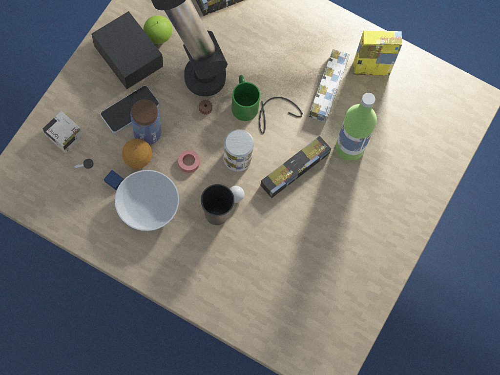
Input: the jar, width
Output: 0.07m.
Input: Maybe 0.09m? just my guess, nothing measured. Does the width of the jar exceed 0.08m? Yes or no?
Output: No.
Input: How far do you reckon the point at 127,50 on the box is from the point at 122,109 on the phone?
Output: 0.15m.
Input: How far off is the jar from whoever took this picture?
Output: 2.4m.
